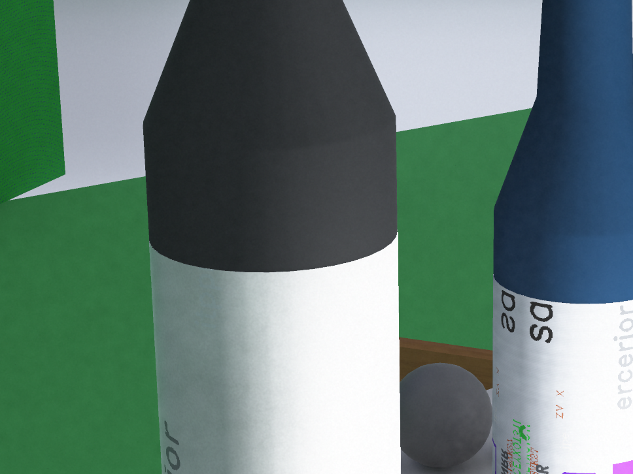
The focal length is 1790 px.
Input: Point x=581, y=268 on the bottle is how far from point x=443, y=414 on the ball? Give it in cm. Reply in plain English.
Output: From point x=443, y=414 on the ball to point x=581, y=268 on the bottle it is 15.1 cm.
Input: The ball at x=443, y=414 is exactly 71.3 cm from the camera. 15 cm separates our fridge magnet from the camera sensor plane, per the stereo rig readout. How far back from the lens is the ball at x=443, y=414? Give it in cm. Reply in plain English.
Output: Seen from the camera, the ball at x=443, y=414 lies at a depth of 71.3 cm.
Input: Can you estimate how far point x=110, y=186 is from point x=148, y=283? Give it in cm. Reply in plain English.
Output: The segment joining point x=148, y=283 and point x=110, y=186 has a length of 102.5 cm.
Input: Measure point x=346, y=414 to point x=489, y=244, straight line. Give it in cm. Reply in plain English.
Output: Going straight from point x=346, y=414 to point x=489, y=244 covers 471.9 cm.
